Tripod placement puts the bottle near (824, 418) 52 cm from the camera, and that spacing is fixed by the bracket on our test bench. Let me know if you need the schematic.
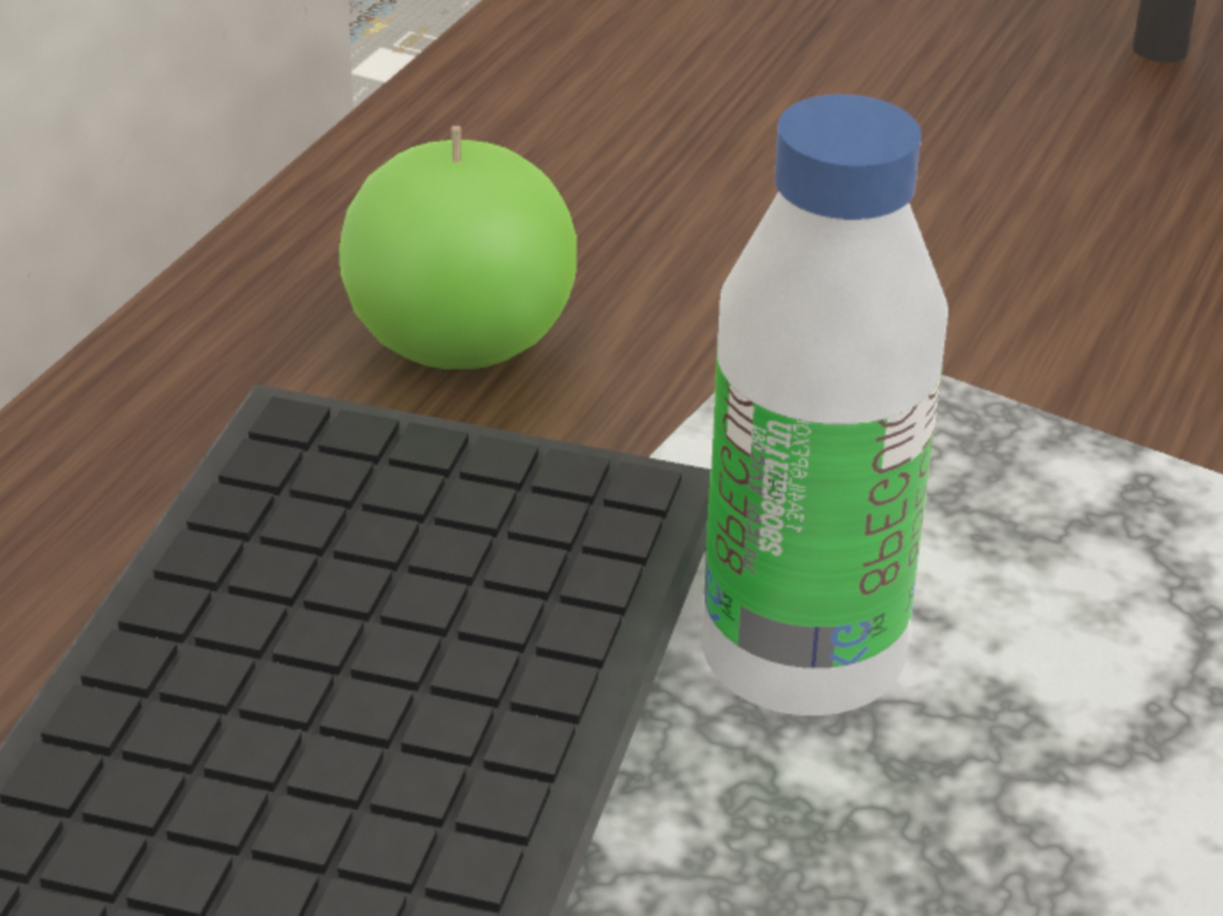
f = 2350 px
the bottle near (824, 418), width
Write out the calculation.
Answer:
Depth ≈ 52.0 cm, as given
Edge pixels: (716, 394), (933, 415)
Span in pixels = √((933 − 716)² + (415 − 394)²) = 218 px
Physical span = depth × span in pixels / focal length = 52.0 × 218 / 2350 = 4.8 cm
